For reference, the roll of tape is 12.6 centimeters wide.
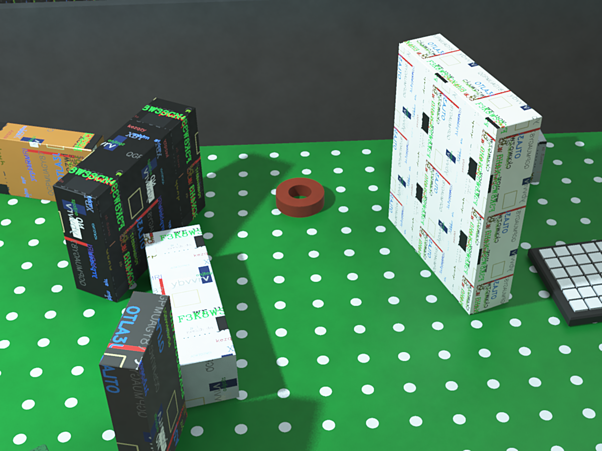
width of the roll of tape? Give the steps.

True size ≈ 12.6 cm (as stated)
Answer: 12.6 cm
